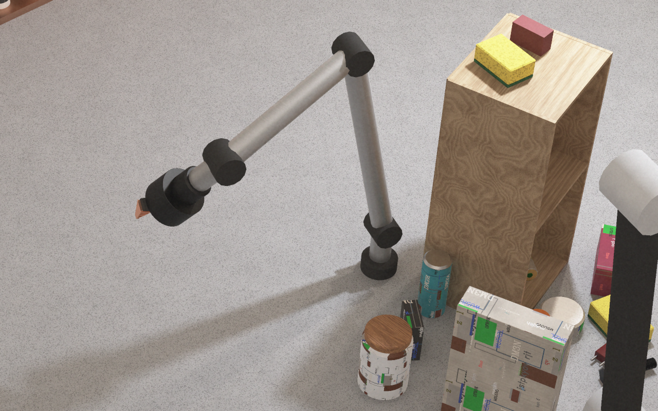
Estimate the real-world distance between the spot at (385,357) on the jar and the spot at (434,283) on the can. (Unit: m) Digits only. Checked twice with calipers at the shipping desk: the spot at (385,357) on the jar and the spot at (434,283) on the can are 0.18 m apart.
0.18

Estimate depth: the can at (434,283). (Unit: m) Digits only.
2.41

